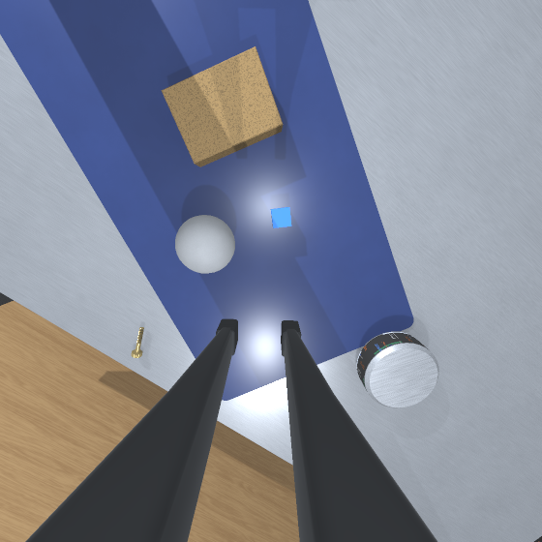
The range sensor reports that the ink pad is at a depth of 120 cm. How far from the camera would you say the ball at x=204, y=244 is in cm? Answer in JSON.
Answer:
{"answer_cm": 22.4}
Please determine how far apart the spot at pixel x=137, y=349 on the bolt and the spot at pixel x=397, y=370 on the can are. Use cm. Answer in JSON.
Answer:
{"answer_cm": 29.9}
